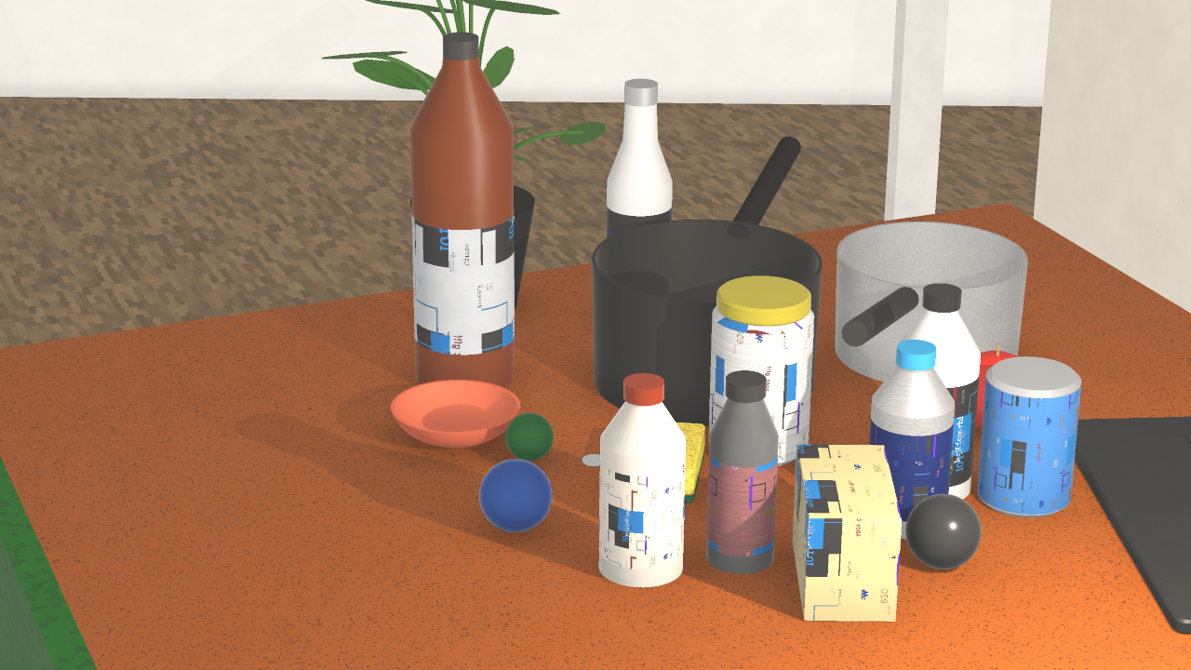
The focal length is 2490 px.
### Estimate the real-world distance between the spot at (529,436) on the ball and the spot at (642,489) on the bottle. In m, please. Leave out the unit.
0.23

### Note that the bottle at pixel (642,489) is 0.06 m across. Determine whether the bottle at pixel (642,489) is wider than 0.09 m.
No.

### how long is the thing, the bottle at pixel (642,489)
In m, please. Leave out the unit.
0.16

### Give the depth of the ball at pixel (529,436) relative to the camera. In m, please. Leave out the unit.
1.95

